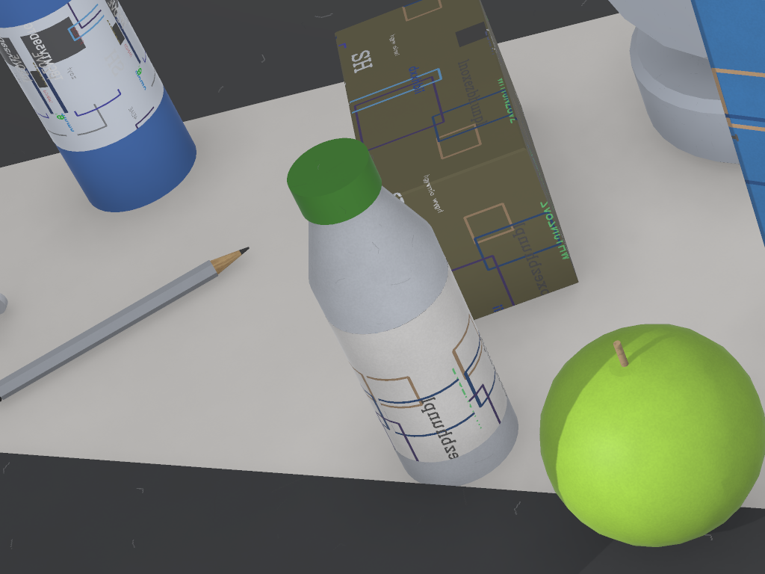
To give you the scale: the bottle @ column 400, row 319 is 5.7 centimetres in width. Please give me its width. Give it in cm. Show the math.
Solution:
Actual size ~ 5.7 cm (as stated)
There's nothing to calculate: the width is 5.7 cm.
